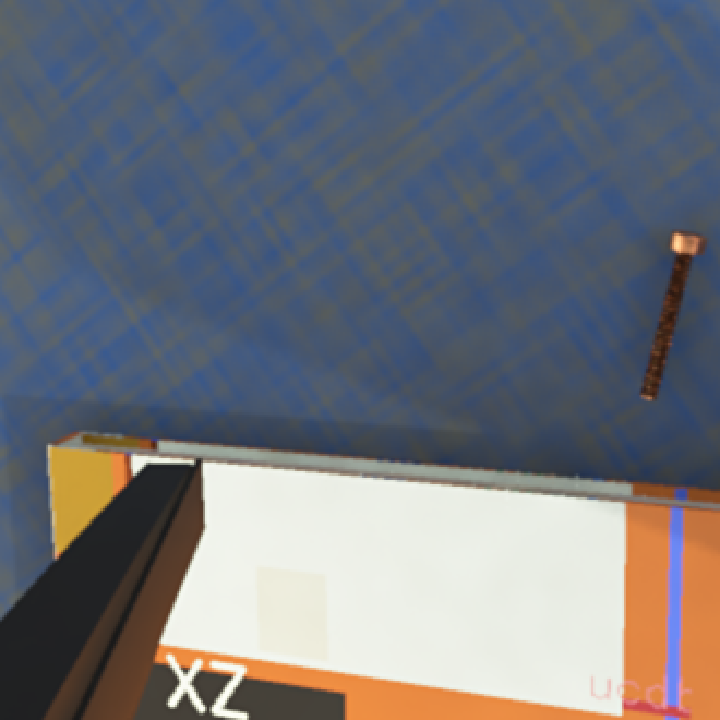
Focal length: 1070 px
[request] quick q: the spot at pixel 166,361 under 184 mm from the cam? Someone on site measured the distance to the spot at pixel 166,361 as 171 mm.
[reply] yes
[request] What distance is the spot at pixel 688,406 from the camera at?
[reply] 143 mm
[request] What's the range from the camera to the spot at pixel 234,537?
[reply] 164 mm
